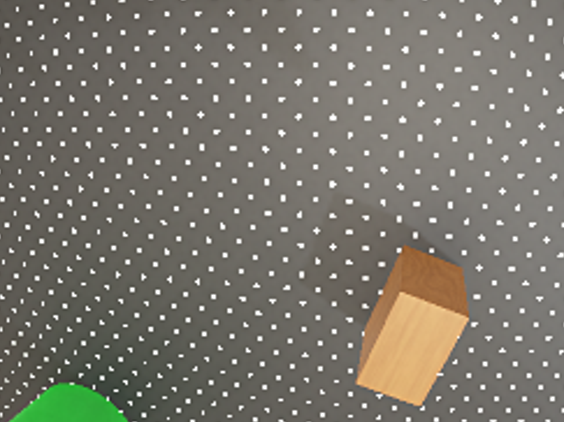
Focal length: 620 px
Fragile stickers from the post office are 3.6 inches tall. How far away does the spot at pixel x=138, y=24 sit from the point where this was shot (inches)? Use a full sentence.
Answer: The scene depth at the spot at pixel x=138, y=24 is 9.5 inches.
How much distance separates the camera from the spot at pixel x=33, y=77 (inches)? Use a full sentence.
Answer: The spot at pixel x=33, y=77 has a depth from the camera of 10.2 inches.
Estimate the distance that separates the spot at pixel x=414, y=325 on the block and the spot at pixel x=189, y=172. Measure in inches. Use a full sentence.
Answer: The spot at pixel x=414, y=325 on the block and the spot at pixel x=189, y=172 are 4.4 inches apart.
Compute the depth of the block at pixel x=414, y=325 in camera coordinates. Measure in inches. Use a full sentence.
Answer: The camera sees the block at pixel x=414, y=325 at a depth of 8.4 inches.
